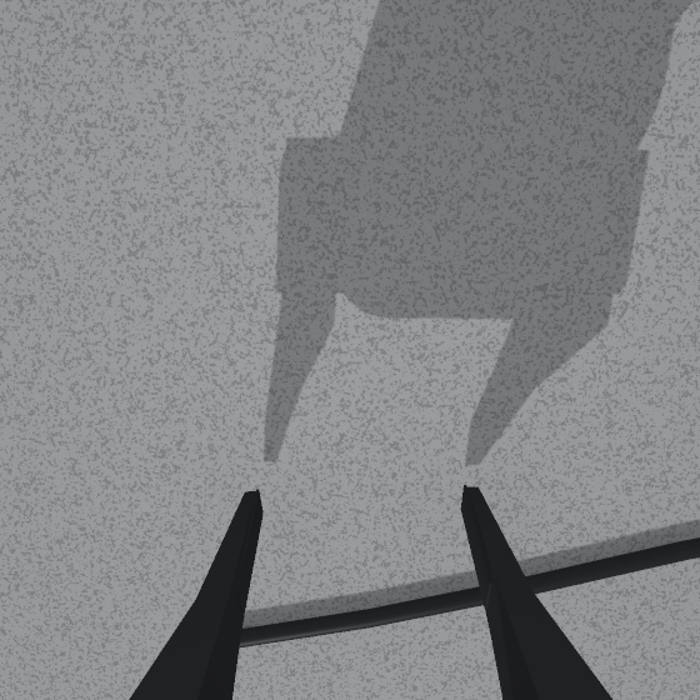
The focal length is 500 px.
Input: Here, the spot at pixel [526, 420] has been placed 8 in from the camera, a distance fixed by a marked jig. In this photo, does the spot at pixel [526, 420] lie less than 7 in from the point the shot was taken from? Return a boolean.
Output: False
